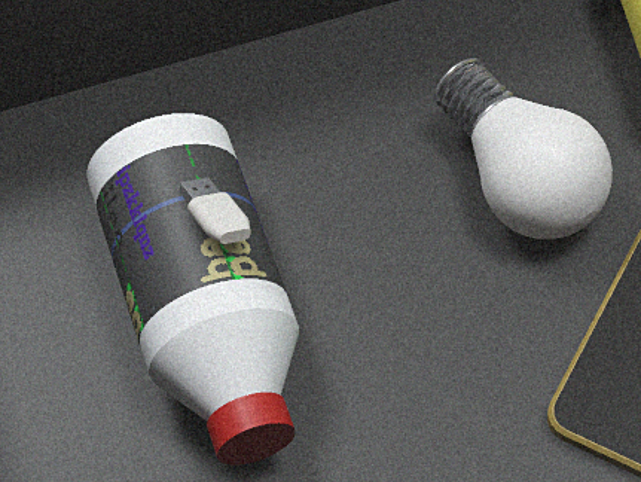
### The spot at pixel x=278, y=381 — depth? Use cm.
Depth: 69.3 cm.

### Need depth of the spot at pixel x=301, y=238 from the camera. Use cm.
76.4 cm.

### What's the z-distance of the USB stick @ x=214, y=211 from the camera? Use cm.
Approximately 68.9 cm.

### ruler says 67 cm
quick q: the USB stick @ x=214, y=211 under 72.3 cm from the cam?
Yes

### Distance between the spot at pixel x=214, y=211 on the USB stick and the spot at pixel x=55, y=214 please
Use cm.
I get 10.7 cm.

